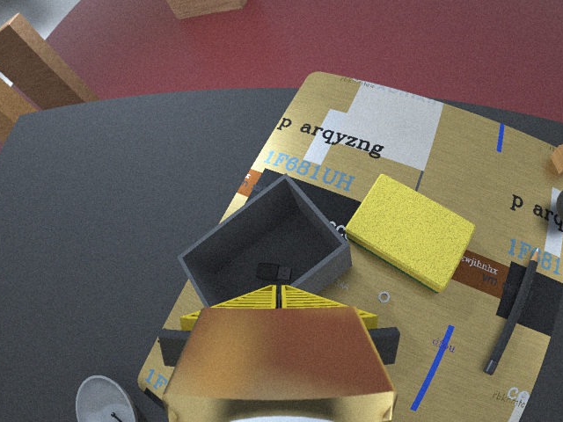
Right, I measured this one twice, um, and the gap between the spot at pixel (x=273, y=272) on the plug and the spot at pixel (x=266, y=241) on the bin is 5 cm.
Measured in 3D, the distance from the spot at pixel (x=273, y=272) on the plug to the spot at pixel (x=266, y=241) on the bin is 5 cm.
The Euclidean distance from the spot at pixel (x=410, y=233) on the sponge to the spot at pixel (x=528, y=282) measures 18 cm.
